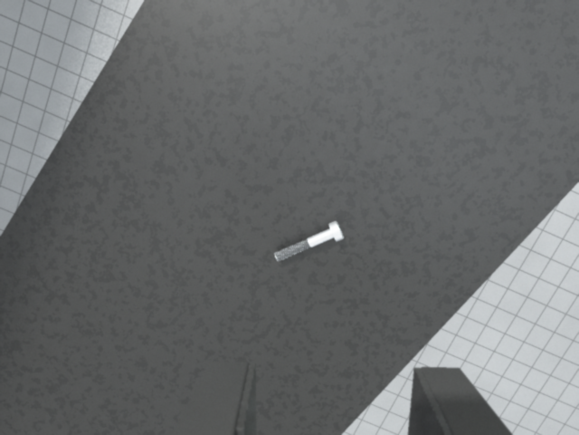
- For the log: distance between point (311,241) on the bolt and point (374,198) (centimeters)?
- 4.4cm
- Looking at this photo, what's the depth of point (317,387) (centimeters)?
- 26.8cm
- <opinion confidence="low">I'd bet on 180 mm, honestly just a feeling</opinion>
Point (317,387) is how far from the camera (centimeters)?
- 26.8cm
